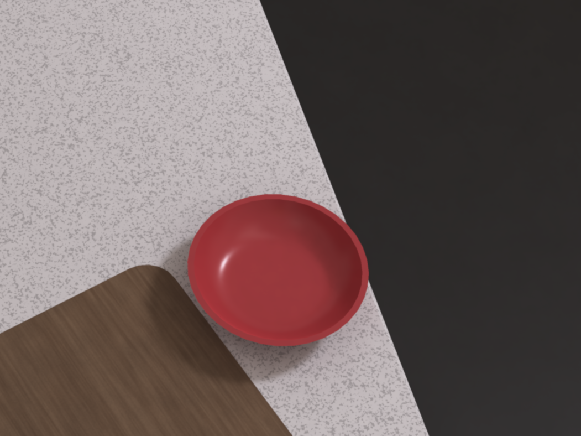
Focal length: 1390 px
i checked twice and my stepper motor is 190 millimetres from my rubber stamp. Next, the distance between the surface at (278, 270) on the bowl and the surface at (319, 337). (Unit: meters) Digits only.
0.05
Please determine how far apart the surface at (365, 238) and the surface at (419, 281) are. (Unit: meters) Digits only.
0.076
